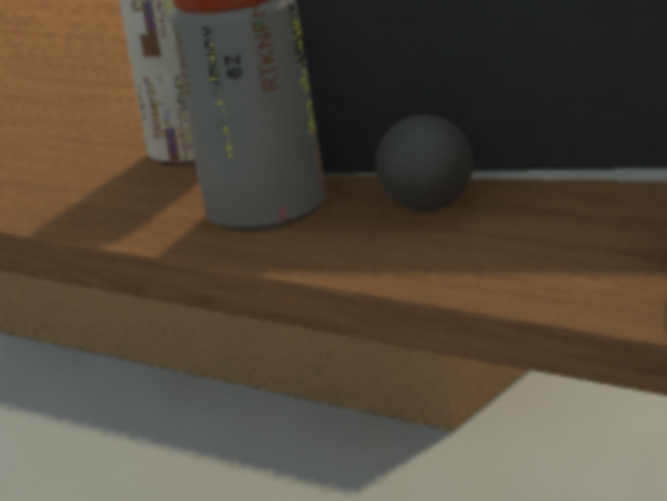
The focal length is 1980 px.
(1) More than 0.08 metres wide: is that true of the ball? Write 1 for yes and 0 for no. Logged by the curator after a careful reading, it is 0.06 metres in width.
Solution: 0.
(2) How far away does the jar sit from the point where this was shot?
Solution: It's 1.26 metres away.
